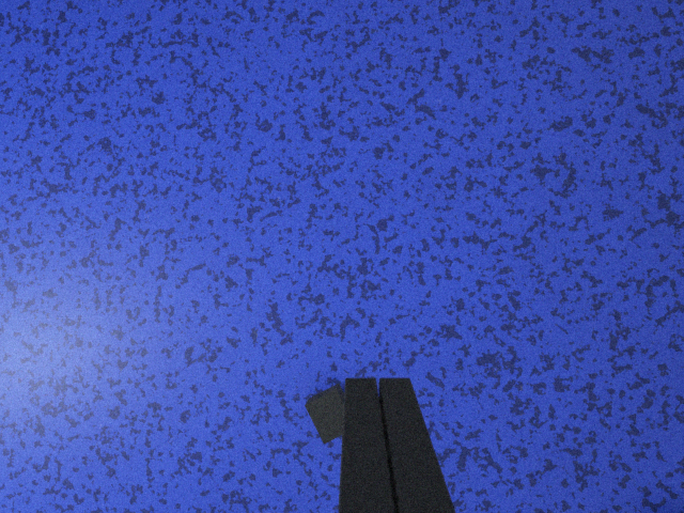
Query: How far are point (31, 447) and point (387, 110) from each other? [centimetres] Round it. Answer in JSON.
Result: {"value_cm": 57}
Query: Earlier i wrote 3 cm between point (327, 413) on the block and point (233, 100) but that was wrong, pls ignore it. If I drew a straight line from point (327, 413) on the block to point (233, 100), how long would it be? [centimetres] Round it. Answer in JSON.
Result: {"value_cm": 37}
